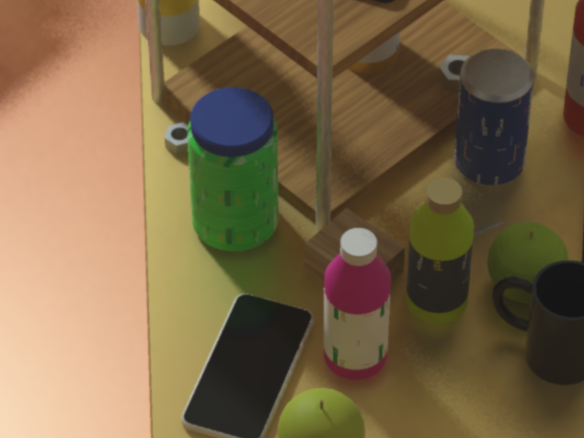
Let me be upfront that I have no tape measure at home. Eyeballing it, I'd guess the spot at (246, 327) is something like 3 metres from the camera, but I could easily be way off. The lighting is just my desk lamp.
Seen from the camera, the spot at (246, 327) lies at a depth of 2.2 metres.
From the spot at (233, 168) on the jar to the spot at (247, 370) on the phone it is 0.2 metres.
